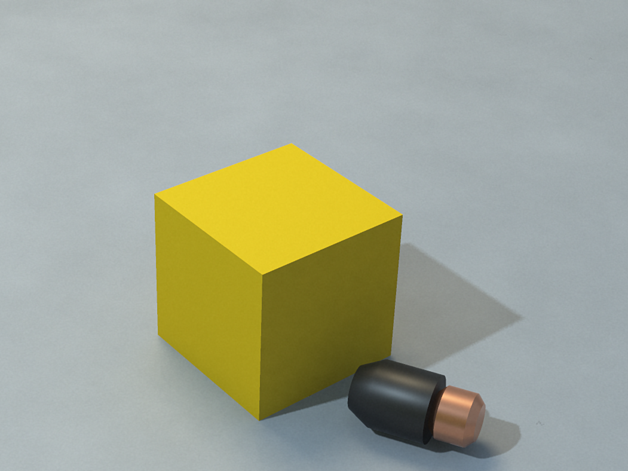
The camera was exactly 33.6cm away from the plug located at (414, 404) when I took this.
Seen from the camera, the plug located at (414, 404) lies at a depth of 33.6cm.
